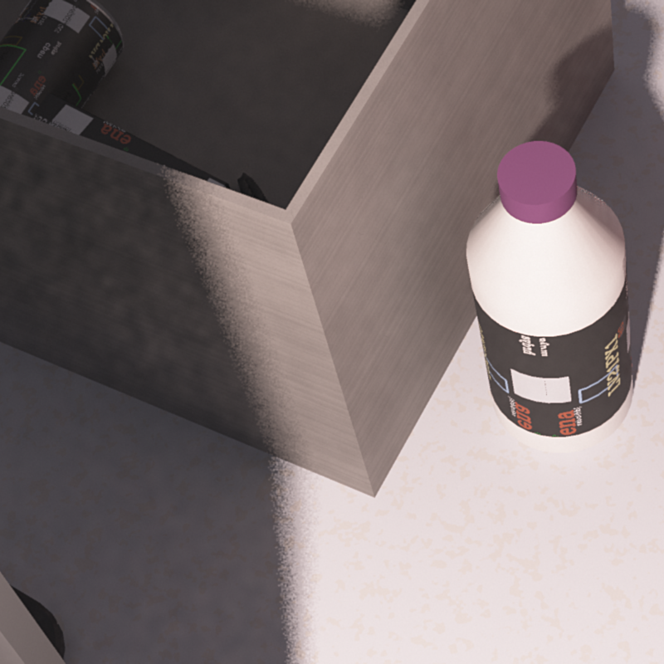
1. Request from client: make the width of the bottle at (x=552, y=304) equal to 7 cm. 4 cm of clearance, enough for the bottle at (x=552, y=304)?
No.
